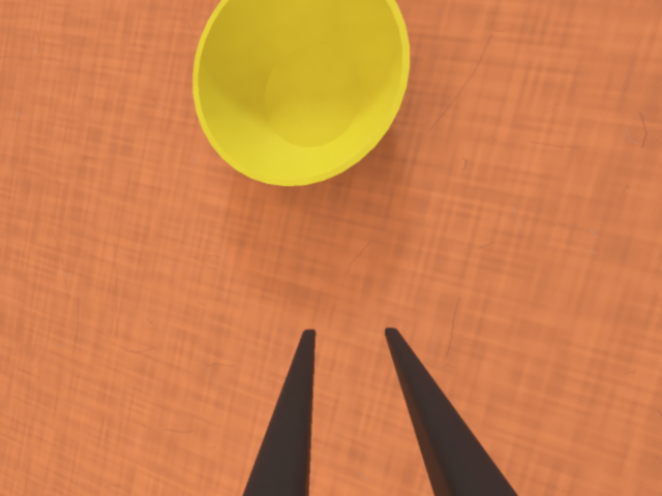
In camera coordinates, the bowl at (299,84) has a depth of 193 mm.
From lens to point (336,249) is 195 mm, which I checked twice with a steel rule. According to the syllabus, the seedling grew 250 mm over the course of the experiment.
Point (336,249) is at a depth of 195 mm.
